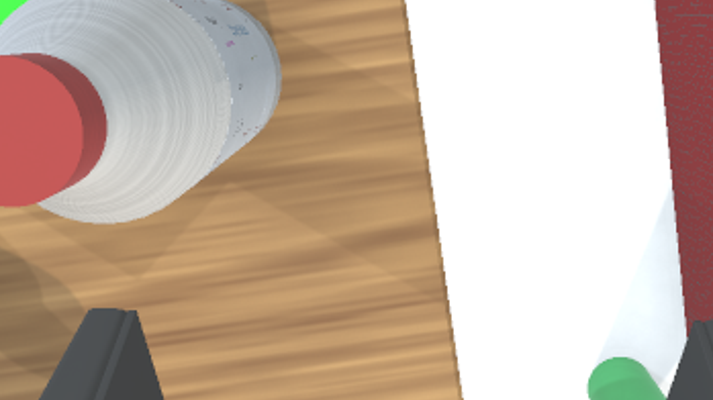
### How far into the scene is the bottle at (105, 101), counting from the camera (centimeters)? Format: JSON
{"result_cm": 17.7}

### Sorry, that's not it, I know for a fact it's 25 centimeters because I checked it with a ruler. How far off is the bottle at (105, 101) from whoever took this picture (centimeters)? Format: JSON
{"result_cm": 25}

